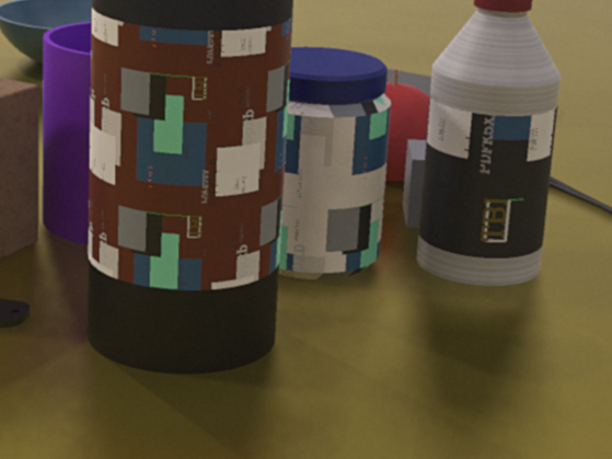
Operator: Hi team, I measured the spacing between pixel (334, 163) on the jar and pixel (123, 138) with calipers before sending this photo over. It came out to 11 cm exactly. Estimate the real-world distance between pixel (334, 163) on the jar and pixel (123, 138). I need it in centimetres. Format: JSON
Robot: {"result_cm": 11}
